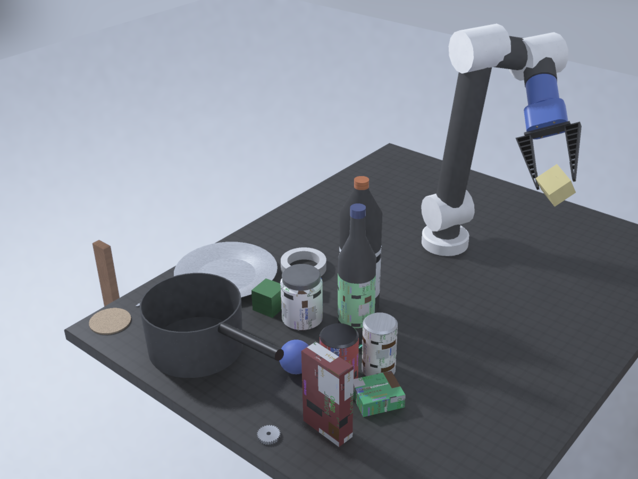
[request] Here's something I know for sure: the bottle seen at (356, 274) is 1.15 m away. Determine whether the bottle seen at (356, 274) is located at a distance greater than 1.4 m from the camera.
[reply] No.
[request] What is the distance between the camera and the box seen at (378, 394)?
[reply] Roughly 1.09 m.
